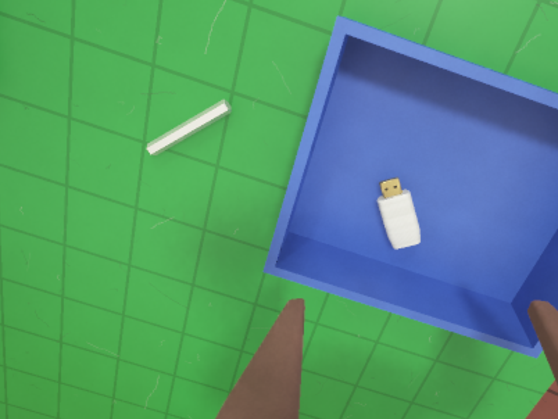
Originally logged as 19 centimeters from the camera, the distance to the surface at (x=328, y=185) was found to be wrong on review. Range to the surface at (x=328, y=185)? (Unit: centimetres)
18.3
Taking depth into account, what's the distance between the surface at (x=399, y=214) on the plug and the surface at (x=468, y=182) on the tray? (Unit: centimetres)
3.1
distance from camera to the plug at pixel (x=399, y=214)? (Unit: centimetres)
17.5
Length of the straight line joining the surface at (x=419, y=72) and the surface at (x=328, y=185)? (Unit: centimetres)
5.7
